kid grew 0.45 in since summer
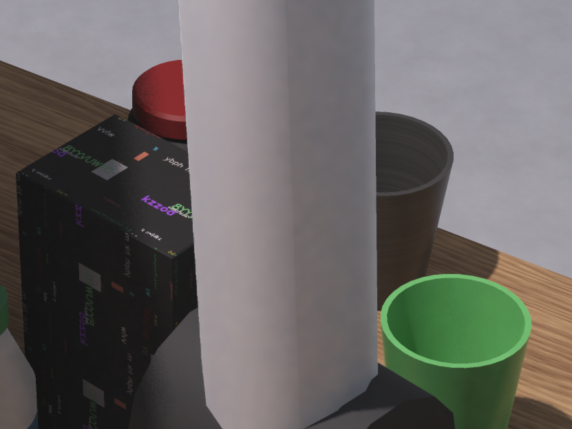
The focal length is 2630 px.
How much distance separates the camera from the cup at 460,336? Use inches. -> 49.6 in
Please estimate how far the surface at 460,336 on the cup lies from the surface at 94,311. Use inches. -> 7.1 in
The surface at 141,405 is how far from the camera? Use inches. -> 43.1 in
